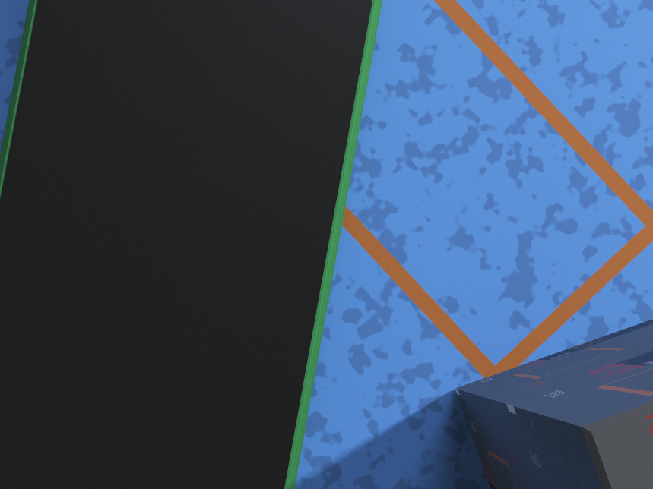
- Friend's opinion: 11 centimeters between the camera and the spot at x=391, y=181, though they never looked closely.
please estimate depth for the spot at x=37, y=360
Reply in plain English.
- I'd estimate 38 centimeters.
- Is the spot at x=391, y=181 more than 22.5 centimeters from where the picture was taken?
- Yes
